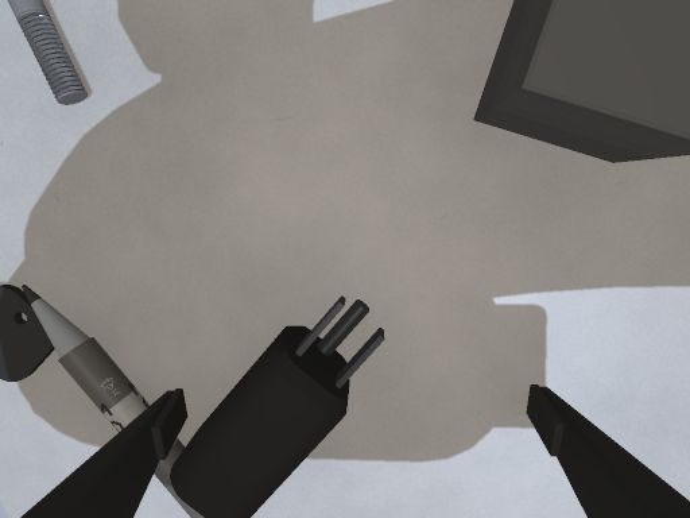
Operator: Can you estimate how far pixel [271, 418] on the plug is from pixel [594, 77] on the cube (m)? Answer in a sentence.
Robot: The straight-line distance between pixel [594, 77] on the cube and pixel [271, 418] on the plug is 0.097 metres.
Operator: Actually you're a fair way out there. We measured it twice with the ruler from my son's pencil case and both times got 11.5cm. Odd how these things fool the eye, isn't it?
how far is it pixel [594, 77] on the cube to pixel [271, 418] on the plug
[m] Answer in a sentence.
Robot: The Euclidean distance from pixel [594, 77] on the cube to pixel [271, 418] on the plug measures 0.115 metres.
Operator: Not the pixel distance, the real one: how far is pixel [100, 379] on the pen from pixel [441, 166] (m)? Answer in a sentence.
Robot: The Euclidean distance from pixel [100, 379] on the pen to pixel [441, 166] measures 0.138 metres.
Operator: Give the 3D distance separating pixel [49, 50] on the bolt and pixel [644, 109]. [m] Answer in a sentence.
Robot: Measured point to point, pixel [49, 50] on the bolt and pixel [644, 109] are 0.165 metres apart.
